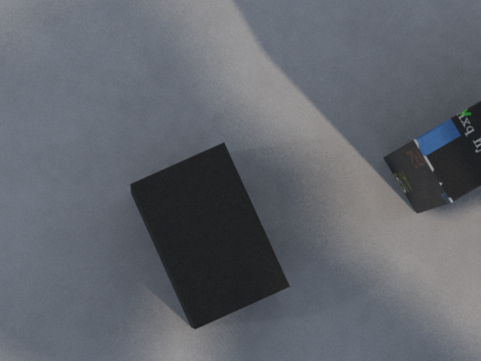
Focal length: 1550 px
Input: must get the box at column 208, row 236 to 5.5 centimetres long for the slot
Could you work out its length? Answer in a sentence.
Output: It comes to about 6.2 centimetres.
